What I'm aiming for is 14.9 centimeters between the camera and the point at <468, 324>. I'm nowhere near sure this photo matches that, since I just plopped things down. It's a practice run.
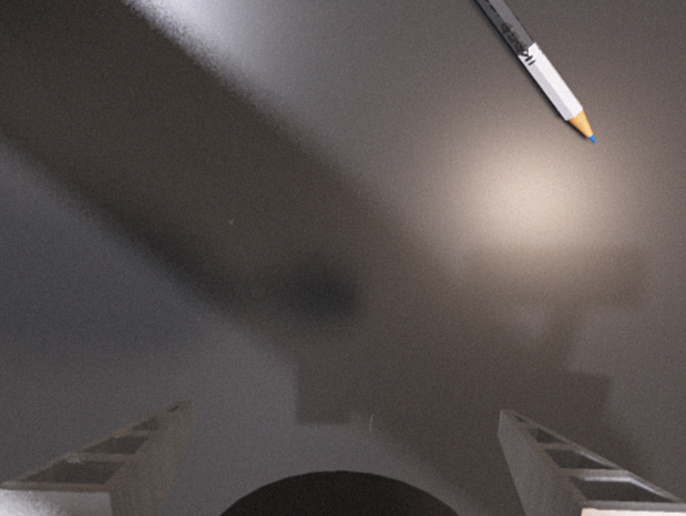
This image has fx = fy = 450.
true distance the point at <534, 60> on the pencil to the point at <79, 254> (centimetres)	22.4
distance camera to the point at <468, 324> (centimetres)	22.9
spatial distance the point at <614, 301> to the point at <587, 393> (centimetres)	5.3
